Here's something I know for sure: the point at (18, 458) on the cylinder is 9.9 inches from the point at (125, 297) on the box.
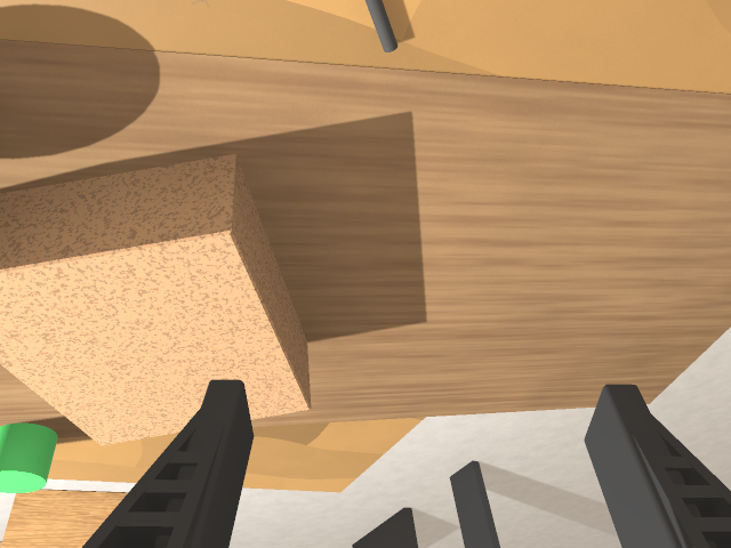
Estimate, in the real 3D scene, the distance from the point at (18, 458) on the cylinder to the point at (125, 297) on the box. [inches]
9.9 inches.
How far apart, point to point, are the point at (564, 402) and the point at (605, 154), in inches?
12 inches.
